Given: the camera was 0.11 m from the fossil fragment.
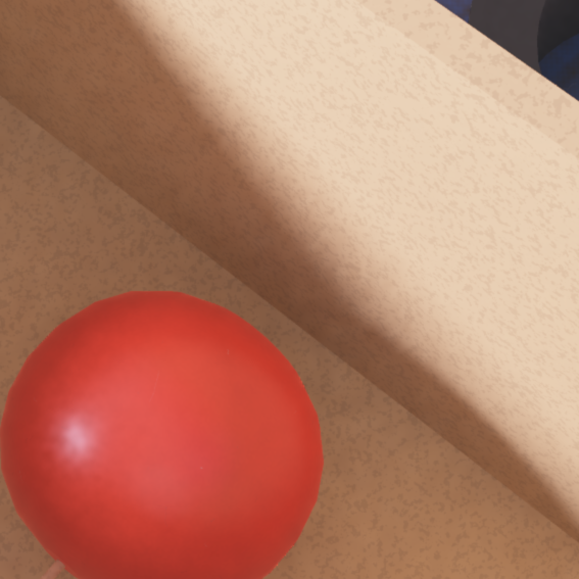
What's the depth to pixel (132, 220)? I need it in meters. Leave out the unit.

0.46

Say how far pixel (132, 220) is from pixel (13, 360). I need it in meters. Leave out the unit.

0.05

